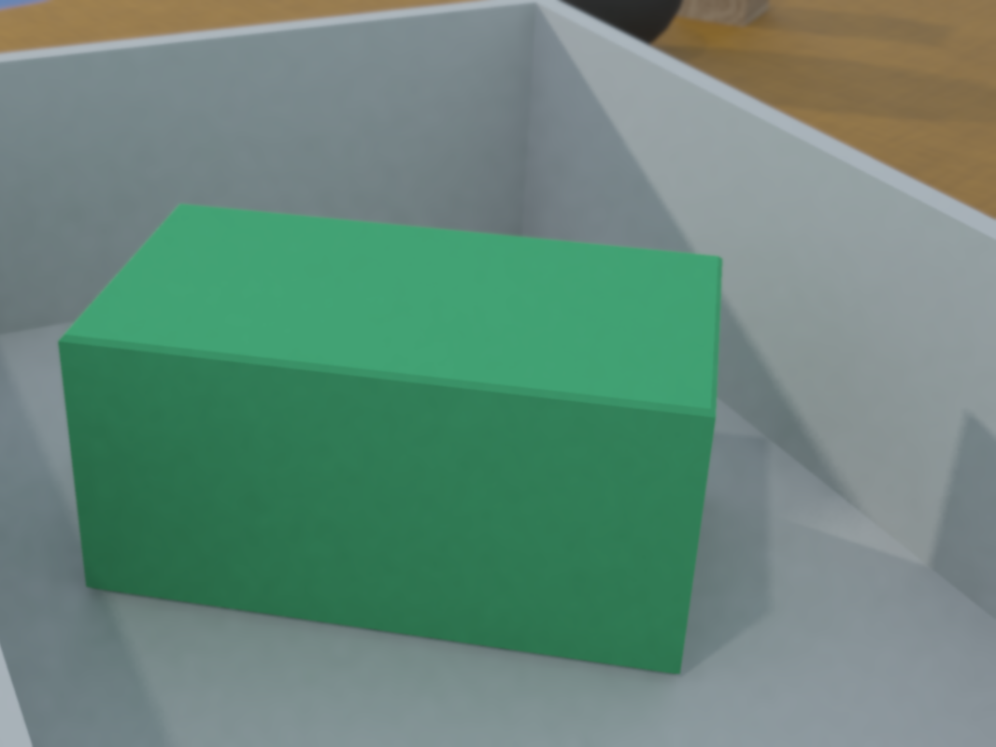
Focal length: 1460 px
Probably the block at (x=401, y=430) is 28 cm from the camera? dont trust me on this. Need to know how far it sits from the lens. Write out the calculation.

True size ≈ 11.6 cm
Endpoints: (61, 376), (708, 466)
Size in pixels = √((708 - 61)² + (466 - 376)²) = 653 px
Distance = focal length · true size / size in pixels = 1460 · 11.6 / 653 = 25.9 cm
